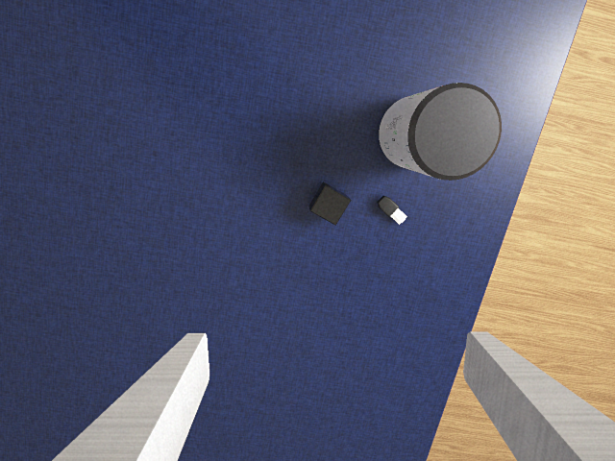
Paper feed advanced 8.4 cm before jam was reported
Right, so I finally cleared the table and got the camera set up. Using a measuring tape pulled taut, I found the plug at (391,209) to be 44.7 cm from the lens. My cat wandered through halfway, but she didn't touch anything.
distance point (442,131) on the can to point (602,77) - 137.3 cm
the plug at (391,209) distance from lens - 44.7 cm
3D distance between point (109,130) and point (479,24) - 43.4 cm
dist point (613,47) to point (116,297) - 164.1 cm
